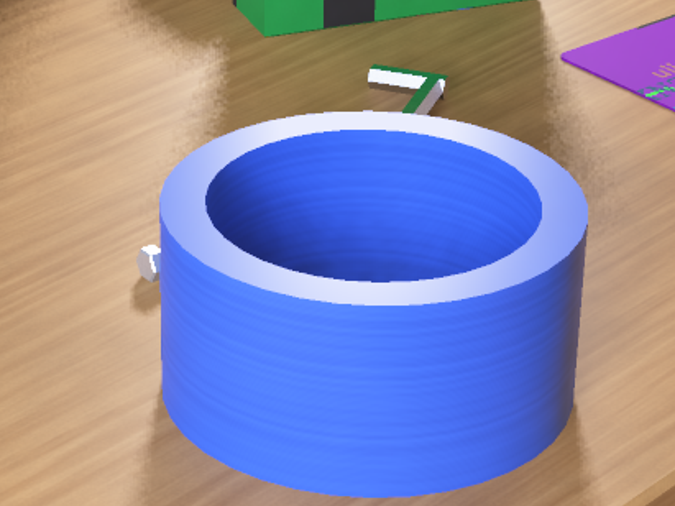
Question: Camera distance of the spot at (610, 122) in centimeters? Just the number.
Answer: 74.4

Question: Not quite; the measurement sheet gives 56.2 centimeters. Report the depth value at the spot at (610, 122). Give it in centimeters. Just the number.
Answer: 56.2

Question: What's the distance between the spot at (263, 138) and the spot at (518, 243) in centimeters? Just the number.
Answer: 4.9

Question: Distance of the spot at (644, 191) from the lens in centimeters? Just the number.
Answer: 53.3

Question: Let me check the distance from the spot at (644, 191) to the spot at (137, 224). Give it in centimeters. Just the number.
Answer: 10.4

